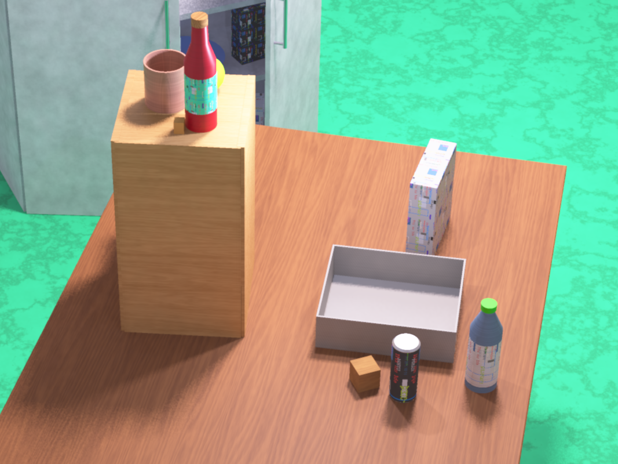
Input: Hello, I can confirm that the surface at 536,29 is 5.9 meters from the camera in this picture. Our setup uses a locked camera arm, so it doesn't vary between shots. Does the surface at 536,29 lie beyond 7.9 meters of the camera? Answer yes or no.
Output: No.
